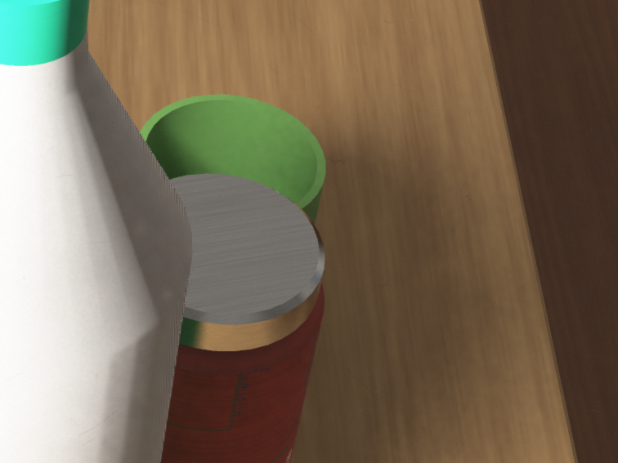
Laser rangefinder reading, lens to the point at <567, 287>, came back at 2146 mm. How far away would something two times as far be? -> 4292 mm
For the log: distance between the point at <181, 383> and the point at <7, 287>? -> roughly 188 mm
